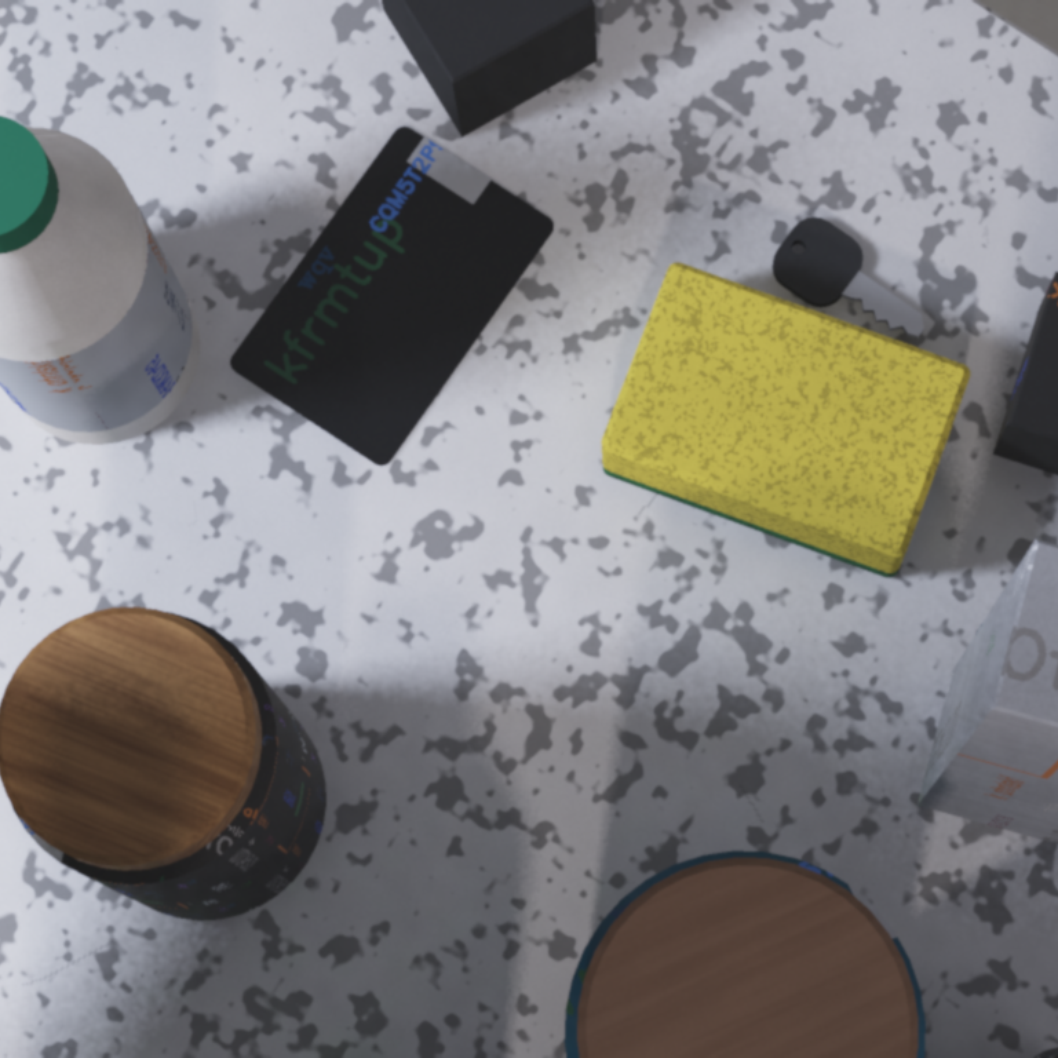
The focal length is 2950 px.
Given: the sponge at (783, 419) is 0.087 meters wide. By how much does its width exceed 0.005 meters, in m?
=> 0.082
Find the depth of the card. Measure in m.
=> 0.839
